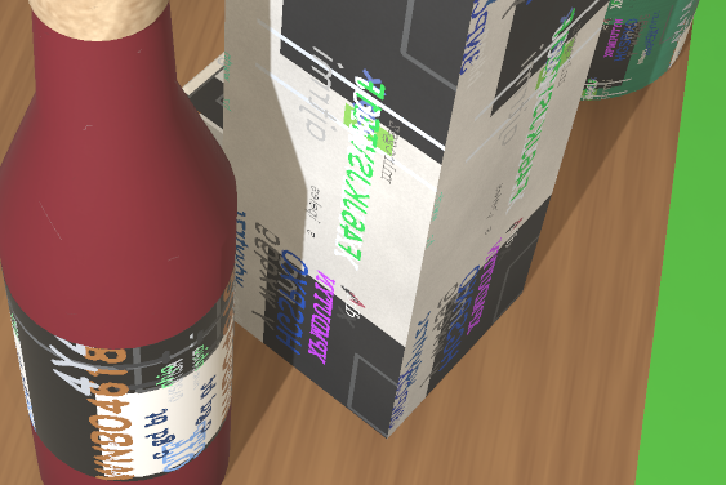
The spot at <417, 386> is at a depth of 518 millimetres.
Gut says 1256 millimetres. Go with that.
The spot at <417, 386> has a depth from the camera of 518 millimetres.
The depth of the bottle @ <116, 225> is 374 millimetres.
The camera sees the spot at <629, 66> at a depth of 590 millimetres.
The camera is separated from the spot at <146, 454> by 457 millimetres.
